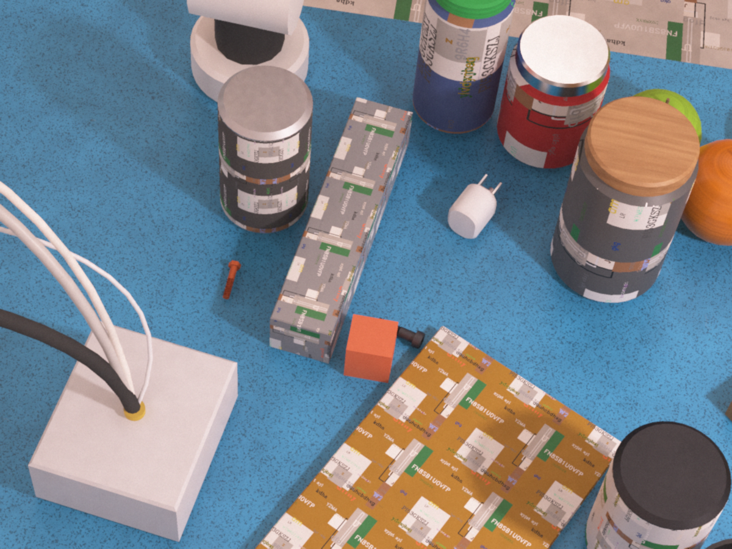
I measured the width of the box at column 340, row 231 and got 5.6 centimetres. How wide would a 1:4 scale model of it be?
1.4 centimetres

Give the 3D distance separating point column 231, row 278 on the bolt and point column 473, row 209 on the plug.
20.9 centimetres

